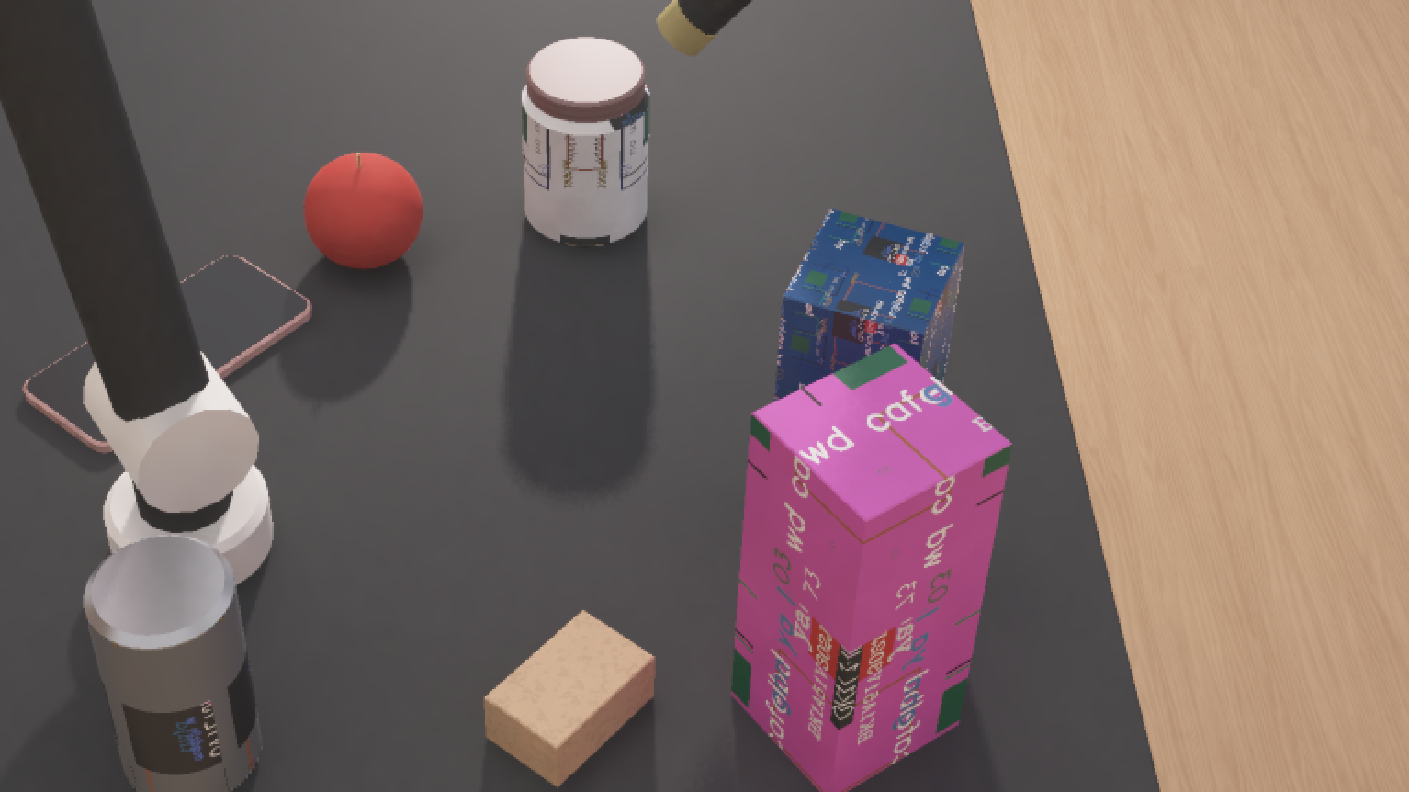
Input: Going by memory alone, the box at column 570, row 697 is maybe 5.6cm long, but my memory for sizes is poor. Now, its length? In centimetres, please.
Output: 7.8
